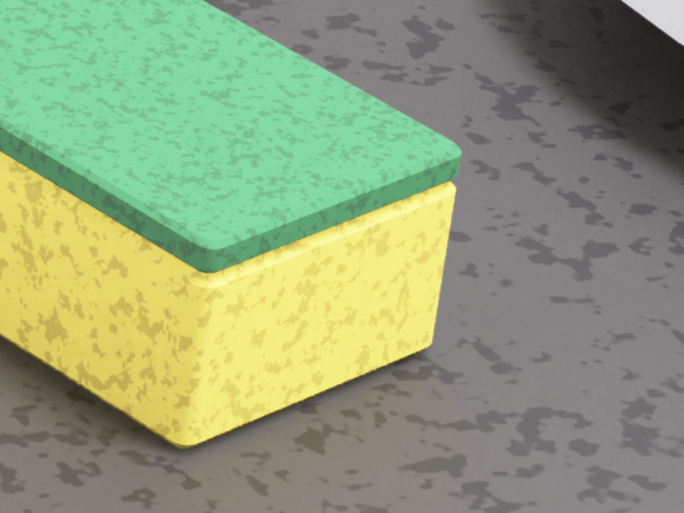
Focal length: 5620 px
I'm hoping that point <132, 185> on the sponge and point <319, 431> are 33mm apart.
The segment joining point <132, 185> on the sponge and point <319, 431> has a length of 52mm.
